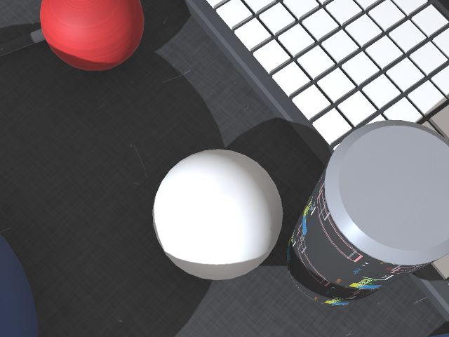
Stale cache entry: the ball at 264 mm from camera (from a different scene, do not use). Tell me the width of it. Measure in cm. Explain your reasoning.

Depth ≈ 28.4 cm
Opposite edges: (171, 260), (263, 168)
Size in pixels = √((263 − 171)² + (260 − 168)²) = 130 px
Focal length ≈ 580 px
Real size = depth × size in pixels / focal length = 28.4 × 130 / 580 = 6.4 cm
